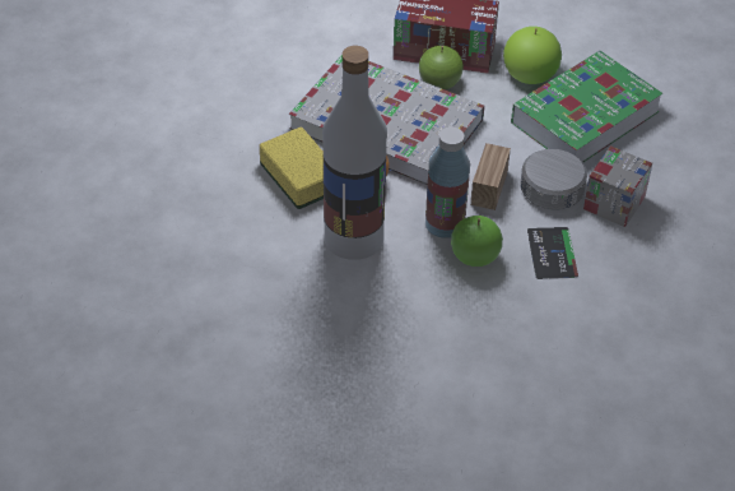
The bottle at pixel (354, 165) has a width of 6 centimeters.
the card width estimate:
4 centimeters.
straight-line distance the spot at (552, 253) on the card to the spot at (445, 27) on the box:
31 centimeters.
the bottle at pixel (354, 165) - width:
6 centimeters.
